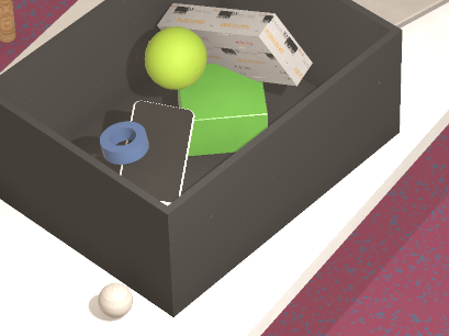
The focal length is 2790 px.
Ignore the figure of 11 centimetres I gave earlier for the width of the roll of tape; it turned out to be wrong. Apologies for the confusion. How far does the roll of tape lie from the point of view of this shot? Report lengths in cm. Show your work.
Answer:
Real size ≈ 5.2 cm
Edges: (102, 148), (146, 137)
Size in pixels = √((146 - 102)² + (148 - 137)²) = 45 px
Distance = focal length · real size / size in pixels = 2790 · 5.2 / 45 = 322.4 cm
